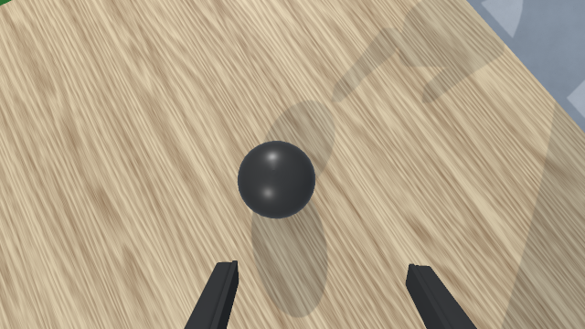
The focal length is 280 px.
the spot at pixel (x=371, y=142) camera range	11 in
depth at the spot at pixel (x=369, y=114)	11.3 in
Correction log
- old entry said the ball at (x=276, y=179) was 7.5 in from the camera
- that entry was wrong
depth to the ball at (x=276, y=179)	8.1 in
